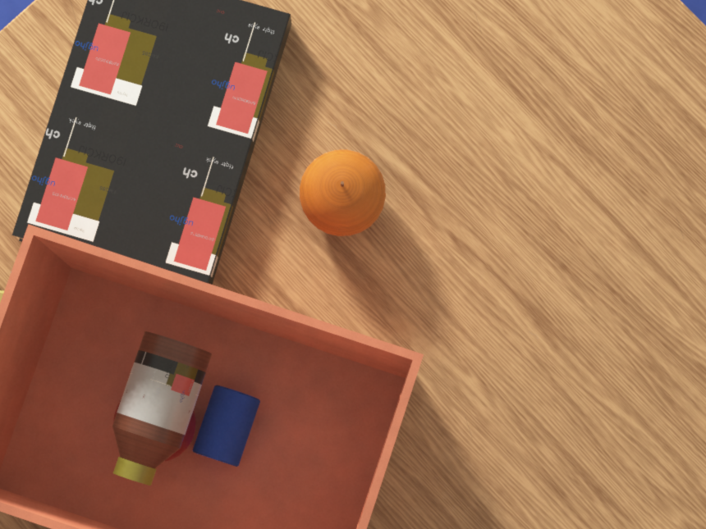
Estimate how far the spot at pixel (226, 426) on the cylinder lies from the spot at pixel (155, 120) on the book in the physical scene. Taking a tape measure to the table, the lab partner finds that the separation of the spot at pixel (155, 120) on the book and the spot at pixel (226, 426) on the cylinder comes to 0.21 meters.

0.21 meters.

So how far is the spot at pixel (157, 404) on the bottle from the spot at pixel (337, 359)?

0.15 meters.

